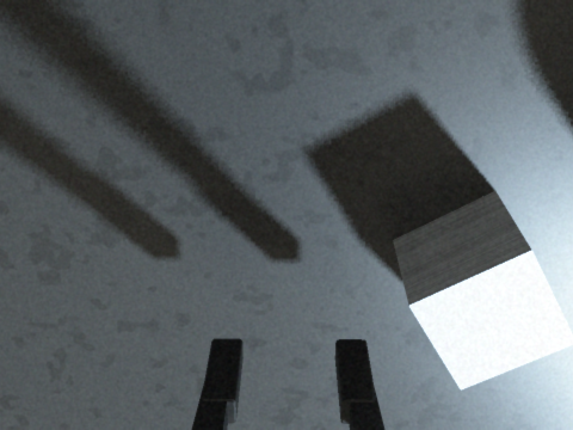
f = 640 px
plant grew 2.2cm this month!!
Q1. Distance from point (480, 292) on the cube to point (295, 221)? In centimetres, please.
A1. 5.5cm

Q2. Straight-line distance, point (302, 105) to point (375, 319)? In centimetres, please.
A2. 7.2cm

